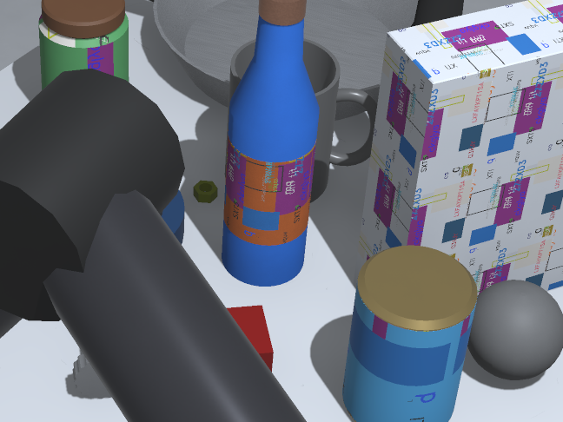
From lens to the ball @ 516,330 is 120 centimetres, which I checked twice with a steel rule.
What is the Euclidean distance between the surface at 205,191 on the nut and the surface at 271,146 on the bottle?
21 centimetres.

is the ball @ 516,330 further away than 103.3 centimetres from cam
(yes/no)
Yes.

